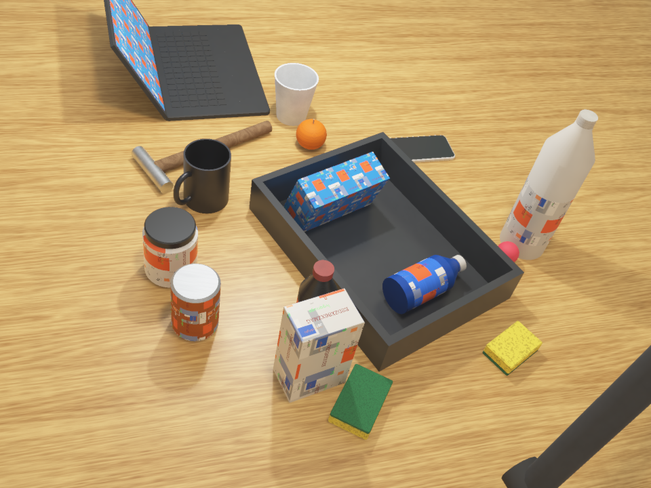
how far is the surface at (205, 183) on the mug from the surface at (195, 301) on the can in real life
277 mm
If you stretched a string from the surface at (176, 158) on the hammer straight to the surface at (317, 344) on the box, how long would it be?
548 mm
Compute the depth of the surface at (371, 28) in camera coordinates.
1803 mm
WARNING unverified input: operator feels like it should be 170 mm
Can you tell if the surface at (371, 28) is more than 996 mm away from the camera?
Yep
